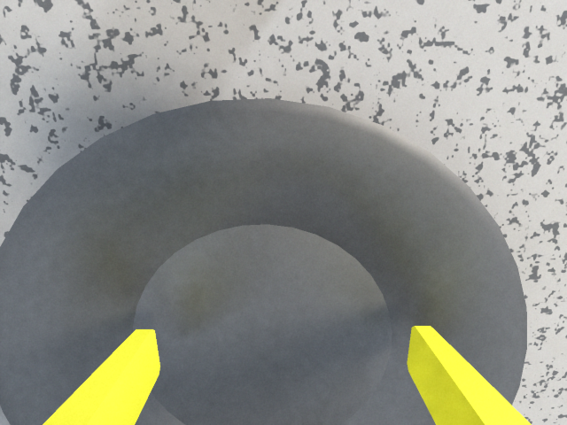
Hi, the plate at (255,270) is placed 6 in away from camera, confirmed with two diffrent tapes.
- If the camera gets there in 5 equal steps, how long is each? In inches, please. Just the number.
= 1.2
